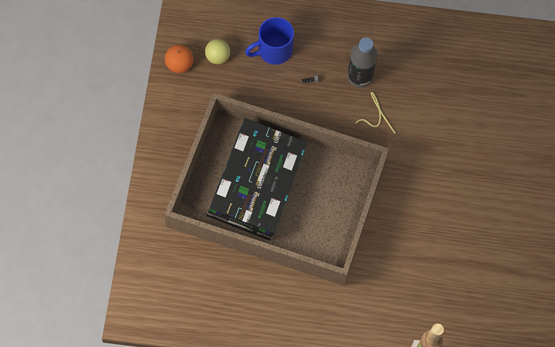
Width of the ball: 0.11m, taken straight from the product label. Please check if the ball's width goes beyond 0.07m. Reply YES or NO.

YES

